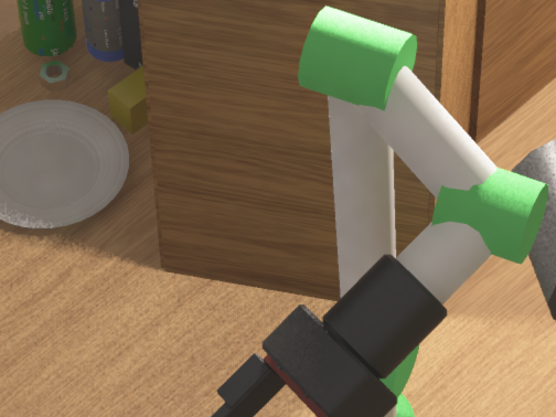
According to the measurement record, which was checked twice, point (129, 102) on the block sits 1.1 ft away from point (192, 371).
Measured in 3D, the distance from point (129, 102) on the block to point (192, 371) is 1.1 ft.
